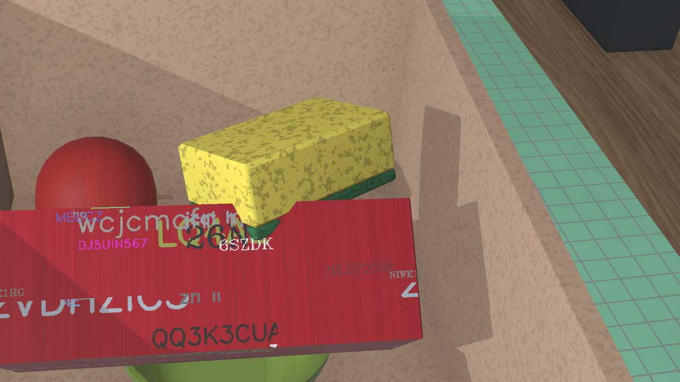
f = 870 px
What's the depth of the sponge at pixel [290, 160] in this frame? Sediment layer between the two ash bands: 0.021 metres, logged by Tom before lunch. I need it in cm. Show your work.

Real size ≈ 10.9 cm
Endpoints: (191, 201), (391, 133)
Apparent size = sqrt((391 - 191)^2 + (201 - 133)^2) = 211 px
Distance from the camera = focal length * real size / apparent size = 870 * 10.9 / 211 = 44.9 cm
